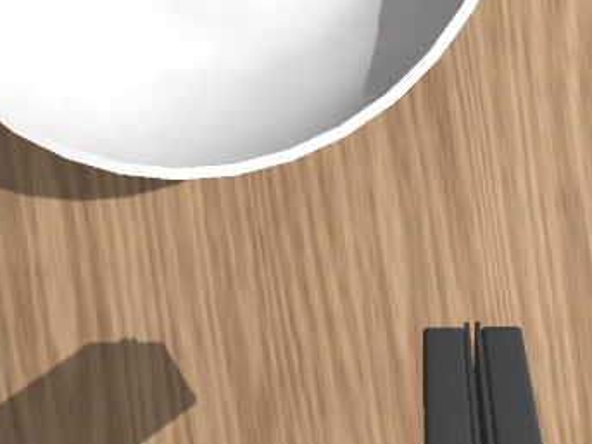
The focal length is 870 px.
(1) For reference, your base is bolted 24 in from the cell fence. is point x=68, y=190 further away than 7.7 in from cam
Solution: Yes.
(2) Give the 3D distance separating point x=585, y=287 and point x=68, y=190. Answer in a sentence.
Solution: Point x=585, y=287 and point x=68, y=190 are 6.3 in apart.
